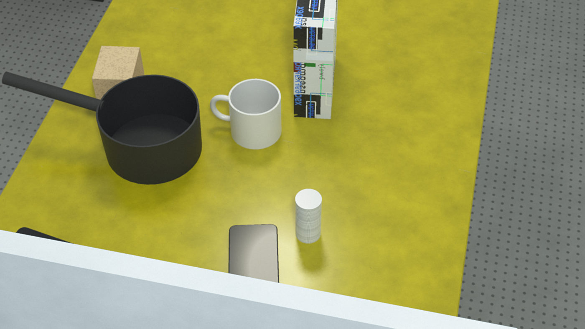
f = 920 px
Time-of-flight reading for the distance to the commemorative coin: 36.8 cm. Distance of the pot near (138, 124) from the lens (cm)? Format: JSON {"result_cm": 162.8}
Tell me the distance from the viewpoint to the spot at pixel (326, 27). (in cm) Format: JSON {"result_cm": 148.5}
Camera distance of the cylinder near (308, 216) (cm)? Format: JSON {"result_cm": 140.6}
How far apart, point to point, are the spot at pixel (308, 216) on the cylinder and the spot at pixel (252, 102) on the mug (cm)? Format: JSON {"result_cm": 30.6}
